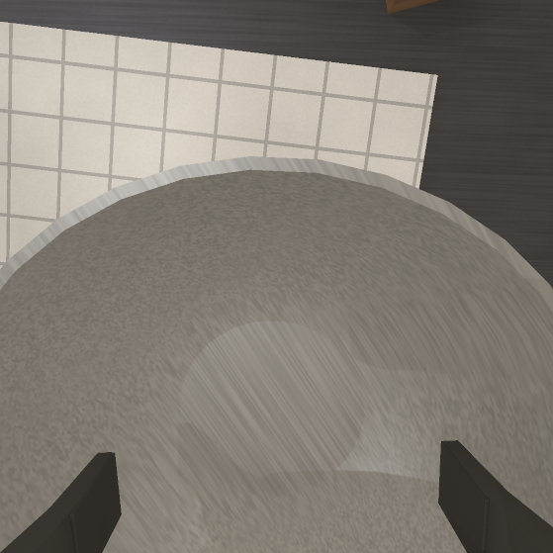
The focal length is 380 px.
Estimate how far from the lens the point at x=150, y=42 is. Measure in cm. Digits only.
14
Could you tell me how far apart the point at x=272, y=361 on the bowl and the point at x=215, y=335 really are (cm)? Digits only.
2.5
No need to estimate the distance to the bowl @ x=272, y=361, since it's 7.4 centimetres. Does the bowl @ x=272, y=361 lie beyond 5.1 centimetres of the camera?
Yes.
